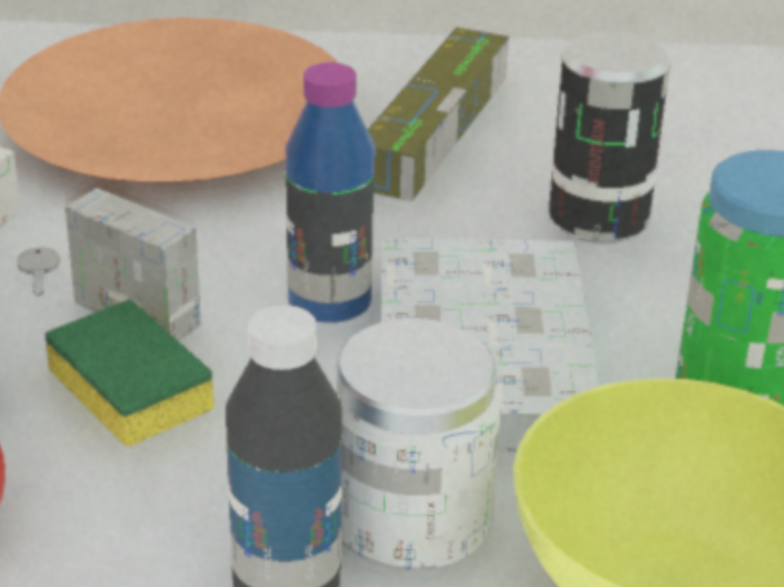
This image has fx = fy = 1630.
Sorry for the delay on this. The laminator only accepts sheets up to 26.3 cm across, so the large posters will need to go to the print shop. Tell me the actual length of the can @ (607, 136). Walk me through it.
Distance from the camera ≈ 102.8 cm
Edge pixels: (593, 240), (619, 32)
Size in pixels = sqrt((619 - 593)^2 + (240 - 32)^2) = 210 px
Actual size = distance from the camera * size in pixels / focal length = 102.8 * 210 / 1630 = 13.2 cm
